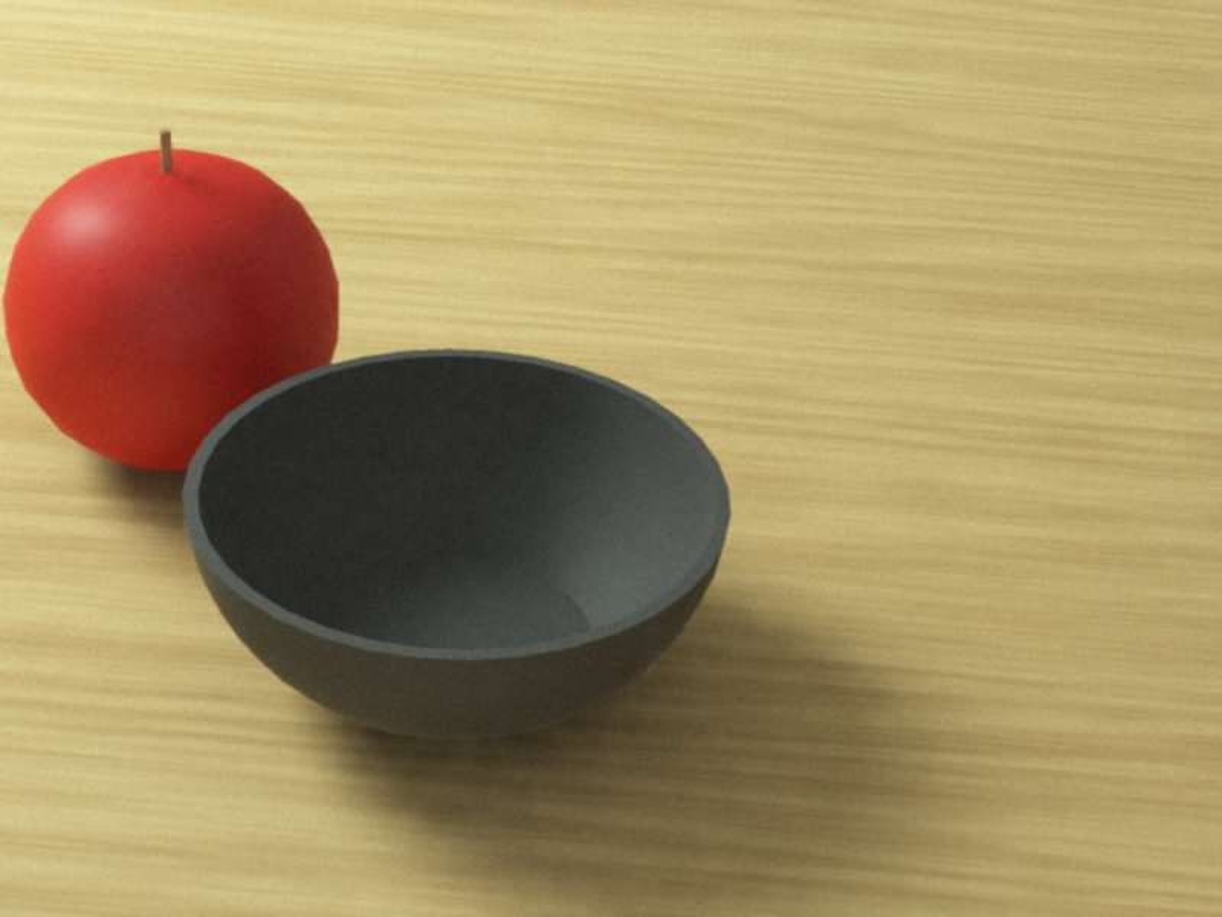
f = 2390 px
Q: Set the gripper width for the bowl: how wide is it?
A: ~4in
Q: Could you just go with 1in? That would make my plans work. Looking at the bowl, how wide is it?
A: ~4in
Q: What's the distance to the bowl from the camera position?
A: ~20.6in
